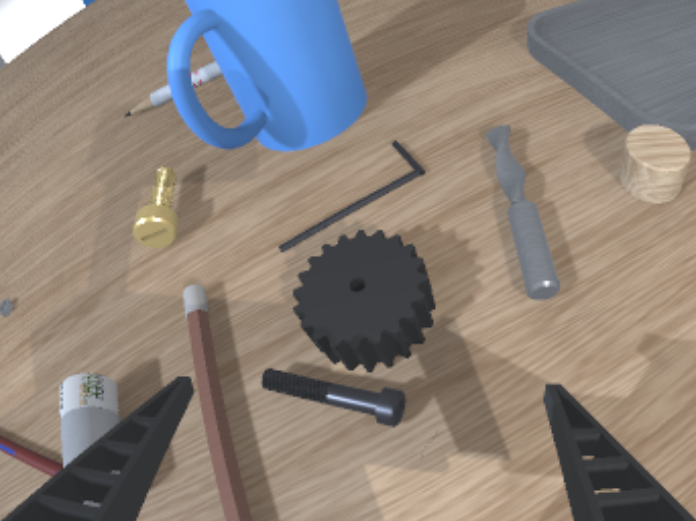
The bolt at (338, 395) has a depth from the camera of 16 cm.
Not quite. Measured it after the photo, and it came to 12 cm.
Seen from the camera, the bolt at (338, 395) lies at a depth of 12 cm.
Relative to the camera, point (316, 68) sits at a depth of 16.6 cm.
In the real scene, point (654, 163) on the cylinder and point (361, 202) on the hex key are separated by 9.2 cm, point to point.
